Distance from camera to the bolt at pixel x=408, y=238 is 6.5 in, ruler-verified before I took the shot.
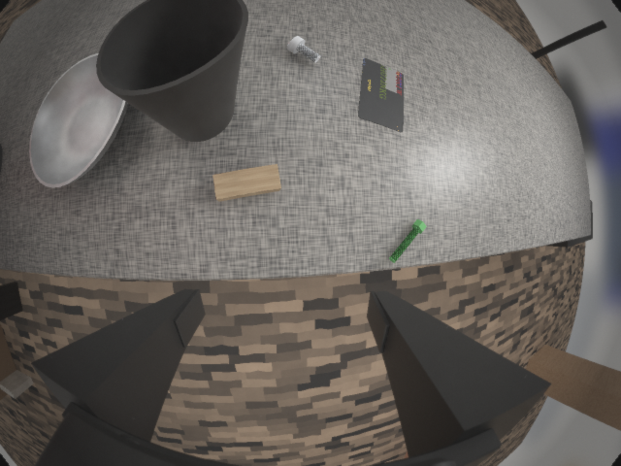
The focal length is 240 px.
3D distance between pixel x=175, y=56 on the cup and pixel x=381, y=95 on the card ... 6.1 in
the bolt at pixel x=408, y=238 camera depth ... 6.5 in
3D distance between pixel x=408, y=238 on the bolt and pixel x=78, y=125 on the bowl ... 11 in
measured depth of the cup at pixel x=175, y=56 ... 3.8 in
